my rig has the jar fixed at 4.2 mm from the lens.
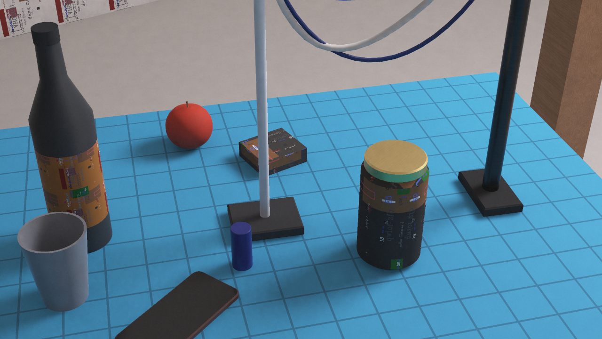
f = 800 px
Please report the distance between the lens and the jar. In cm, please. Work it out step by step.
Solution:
4.2 mm can't be right, so I'll go by the picture.
Actual size ≈ 8.0 cm
Opposite edges: (359, 201), (424, 208)
Size in the image = √((424 - 359)² + (208 - 201)²) = 65 px
Distance = focal length × actual size / size in the image = 800 × 8.0 / 65 = 98.5 cm
